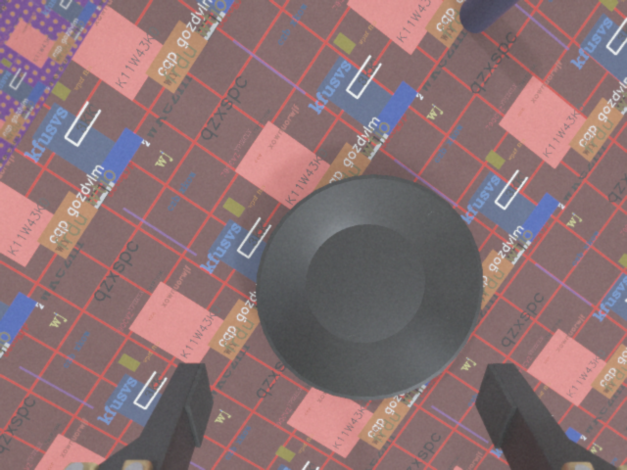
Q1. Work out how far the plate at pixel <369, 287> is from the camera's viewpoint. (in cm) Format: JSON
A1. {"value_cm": 27.9}

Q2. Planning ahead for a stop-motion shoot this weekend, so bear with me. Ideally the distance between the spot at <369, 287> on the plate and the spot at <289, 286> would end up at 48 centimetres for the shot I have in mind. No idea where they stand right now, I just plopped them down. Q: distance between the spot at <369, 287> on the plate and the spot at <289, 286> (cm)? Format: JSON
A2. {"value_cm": 6.6}

